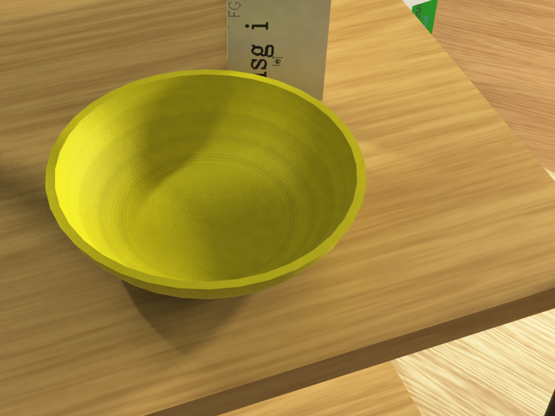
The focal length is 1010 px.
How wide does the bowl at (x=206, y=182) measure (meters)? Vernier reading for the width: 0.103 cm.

It looks closer to 0.103 metres, so I'd double-check that 0.103 cm.

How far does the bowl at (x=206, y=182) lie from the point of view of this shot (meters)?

0.361 metres.

